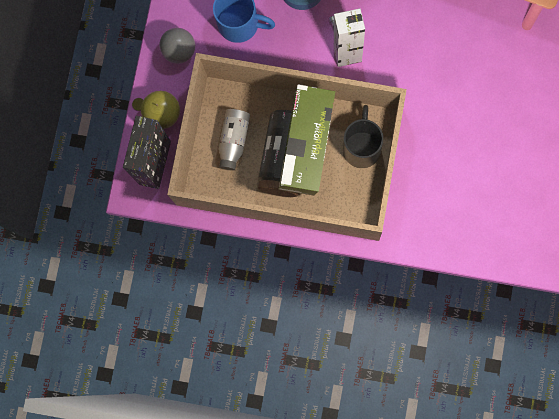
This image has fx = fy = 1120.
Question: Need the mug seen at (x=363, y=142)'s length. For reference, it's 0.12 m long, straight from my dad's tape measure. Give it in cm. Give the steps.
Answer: Actual size = 12.0 cm (your figure)
There's nothing to calculate: the length is 12.0 cm.
